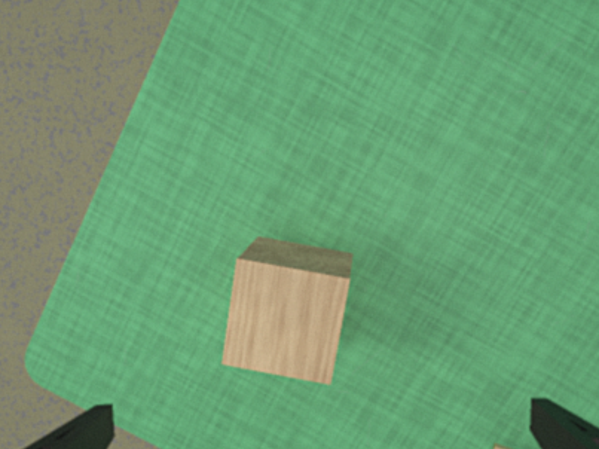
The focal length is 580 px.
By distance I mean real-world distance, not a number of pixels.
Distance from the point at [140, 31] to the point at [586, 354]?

26.8 cm

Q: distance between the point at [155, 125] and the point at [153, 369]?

12.7 cm

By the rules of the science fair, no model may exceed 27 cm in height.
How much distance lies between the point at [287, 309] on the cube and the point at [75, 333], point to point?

13.4 cm

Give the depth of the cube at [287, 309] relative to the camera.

24.6 cm

